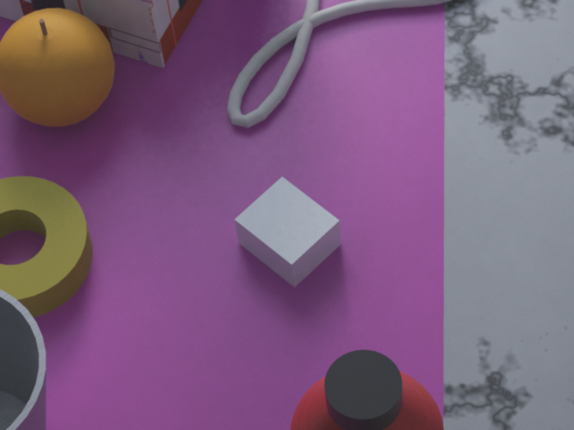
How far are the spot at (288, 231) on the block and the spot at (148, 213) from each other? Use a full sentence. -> Measured point to point, the spot at (288, 231) on the block and the spot at (148, 213) are 8 cm apart.
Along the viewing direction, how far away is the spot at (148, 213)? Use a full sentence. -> The depth at the spot at (148, 213) is 92.6 cm.
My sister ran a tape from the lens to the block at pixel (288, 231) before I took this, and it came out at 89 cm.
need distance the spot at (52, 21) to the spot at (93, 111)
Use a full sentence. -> The distance from the spot at (52, 21) to the spot at (93, 111) is 5.1 cm.
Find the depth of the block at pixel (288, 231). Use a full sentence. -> The depth at the block at pixel (288, 231) is 89 cm.
